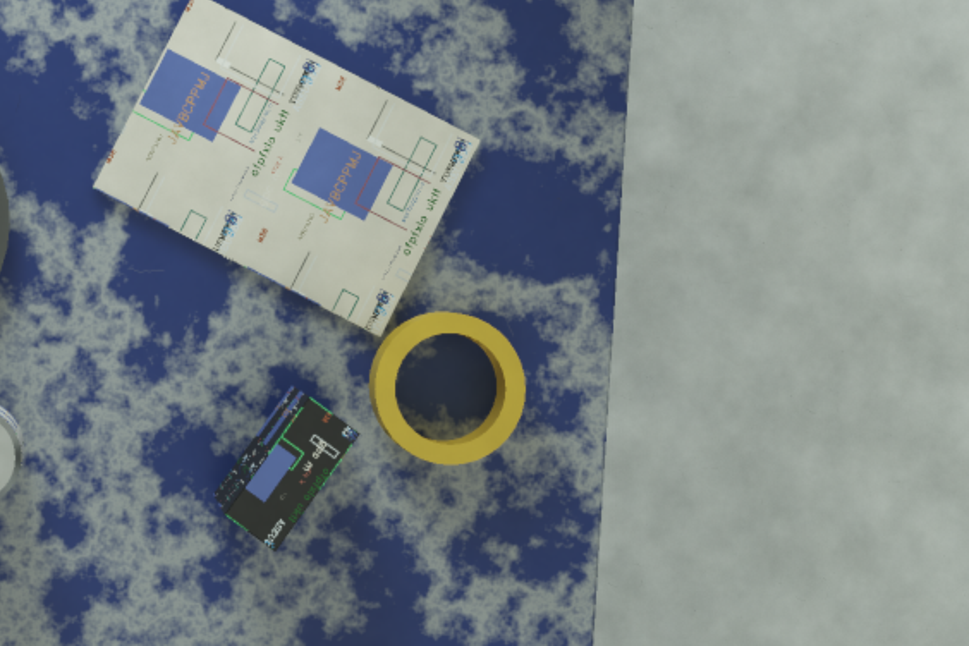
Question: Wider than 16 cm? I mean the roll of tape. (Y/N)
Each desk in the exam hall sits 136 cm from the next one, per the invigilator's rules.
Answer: N

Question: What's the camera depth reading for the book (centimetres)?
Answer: About 231 cm

